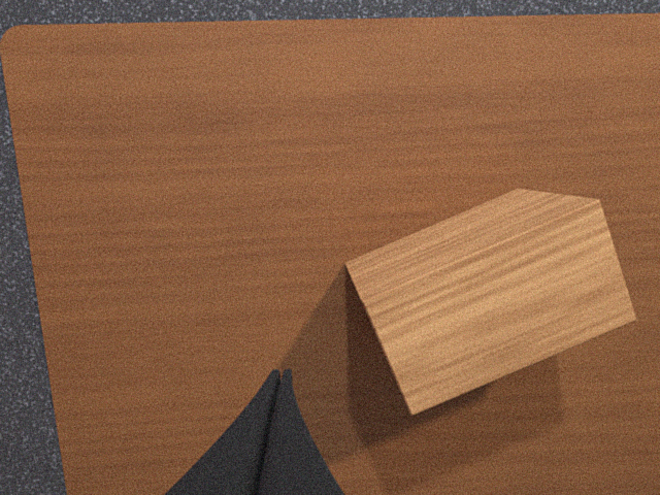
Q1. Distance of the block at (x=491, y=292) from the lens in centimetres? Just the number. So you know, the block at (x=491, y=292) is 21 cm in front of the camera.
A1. 21

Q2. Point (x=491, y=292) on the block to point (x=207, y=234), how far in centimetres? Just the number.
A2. 16

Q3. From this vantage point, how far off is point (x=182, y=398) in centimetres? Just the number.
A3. 29

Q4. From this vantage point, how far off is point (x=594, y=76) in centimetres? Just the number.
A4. 27

